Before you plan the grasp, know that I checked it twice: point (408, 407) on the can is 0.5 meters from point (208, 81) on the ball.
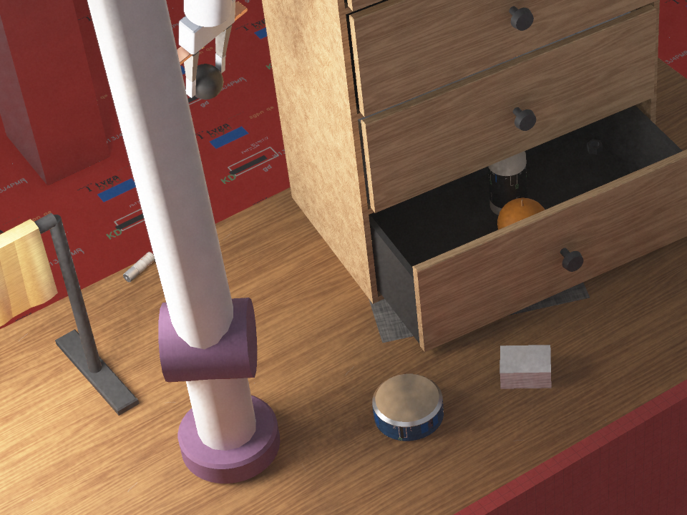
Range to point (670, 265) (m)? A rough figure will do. about 2.6 meters
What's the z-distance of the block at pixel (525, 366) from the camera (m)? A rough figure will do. about 2.4 meters
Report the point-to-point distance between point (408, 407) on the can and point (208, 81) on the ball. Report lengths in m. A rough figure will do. 0.5 meters
